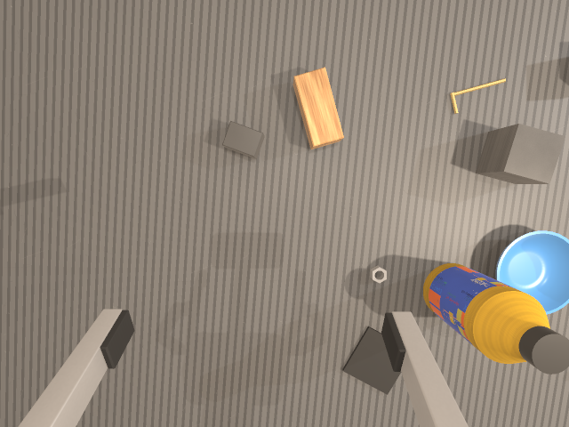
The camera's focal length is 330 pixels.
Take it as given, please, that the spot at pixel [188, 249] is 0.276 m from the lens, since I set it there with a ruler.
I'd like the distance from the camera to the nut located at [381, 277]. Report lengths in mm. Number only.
276
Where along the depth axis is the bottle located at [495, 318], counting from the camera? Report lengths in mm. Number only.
197
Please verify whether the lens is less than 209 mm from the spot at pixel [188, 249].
No
